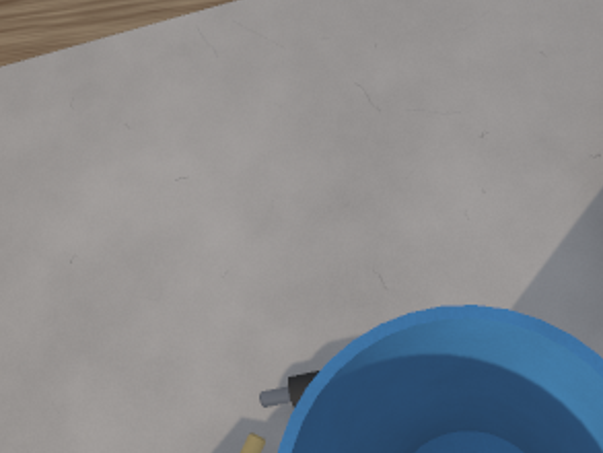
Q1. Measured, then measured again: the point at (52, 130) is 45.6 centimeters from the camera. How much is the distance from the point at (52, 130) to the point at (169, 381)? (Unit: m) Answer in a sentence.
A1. The direct distance between the point at (52, 130) and the point at (169, 381) works out to 0.147 meters.

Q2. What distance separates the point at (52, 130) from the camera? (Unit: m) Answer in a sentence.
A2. The point at (52, 130) sits 0.456 meters from the camera.

